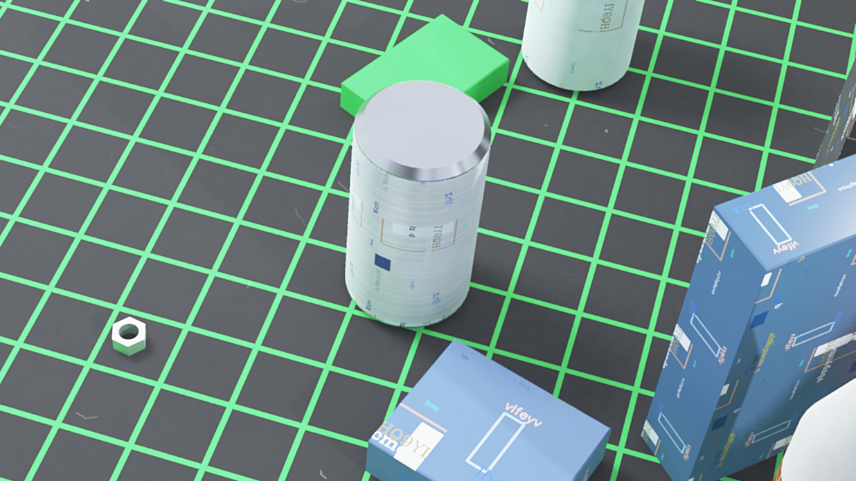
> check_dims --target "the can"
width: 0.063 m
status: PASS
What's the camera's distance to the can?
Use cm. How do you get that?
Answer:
Real span = 6.3 cm (given)
Edges: (349, 194), (479, 213)
Span in the image = sqrt((479 - 349)^2 + (213 - 194)^2) = 131 px
Focal length: about 1640 px
Distance = focal length * real span / span in the image = 1640 * 6.3 / 131 = 78.9 cm
